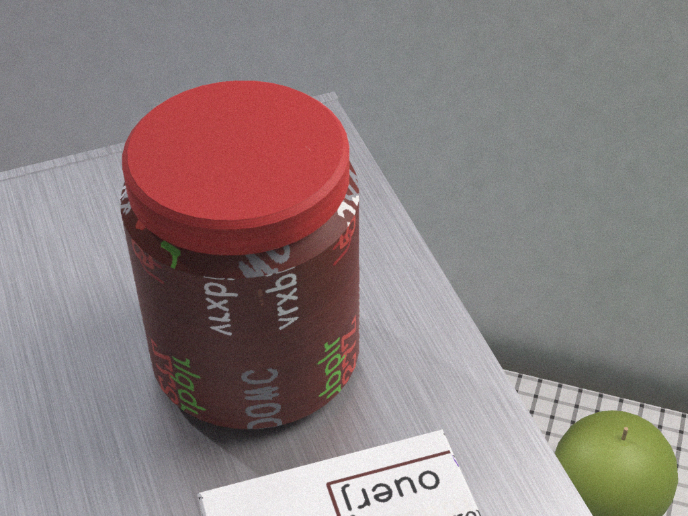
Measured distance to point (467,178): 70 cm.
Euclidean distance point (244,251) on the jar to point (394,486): 8 cm
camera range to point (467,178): 70 cm
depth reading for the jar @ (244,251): 33 cm
